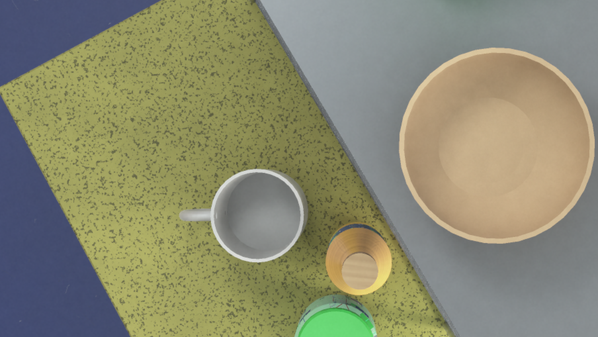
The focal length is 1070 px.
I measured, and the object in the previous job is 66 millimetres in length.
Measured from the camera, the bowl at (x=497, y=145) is 691 millimetres away.
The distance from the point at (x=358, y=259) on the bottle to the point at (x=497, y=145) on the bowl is 222 millimetres.
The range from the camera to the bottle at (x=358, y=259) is 878 millimetres.
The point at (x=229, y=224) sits 1109 millimetres from the camera.
